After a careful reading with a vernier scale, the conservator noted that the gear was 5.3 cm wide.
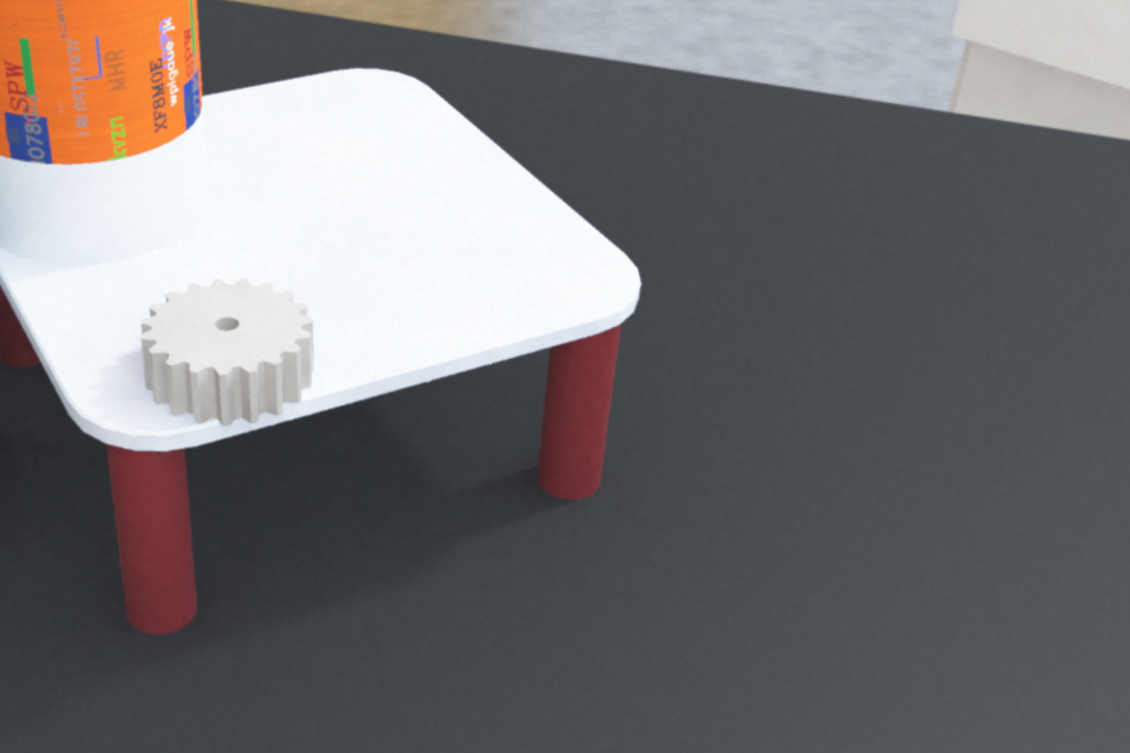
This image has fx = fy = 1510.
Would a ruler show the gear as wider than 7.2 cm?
no
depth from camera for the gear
~46.8 cm
